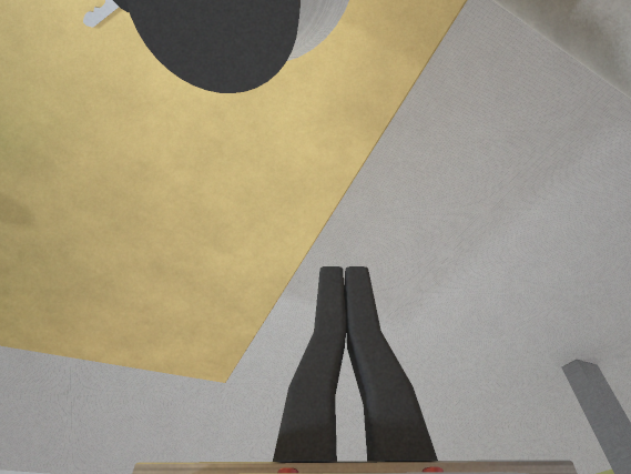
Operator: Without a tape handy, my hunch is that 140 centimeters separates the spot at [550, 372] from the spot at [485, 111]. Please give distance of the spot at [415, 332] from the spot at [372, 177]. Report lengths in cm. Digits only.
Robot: 97
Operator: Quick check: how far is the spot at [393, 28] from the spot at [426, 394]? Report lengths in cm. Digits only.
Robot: 246
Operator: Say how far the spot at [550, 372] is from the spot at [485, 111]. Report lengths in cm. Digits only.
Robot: 183
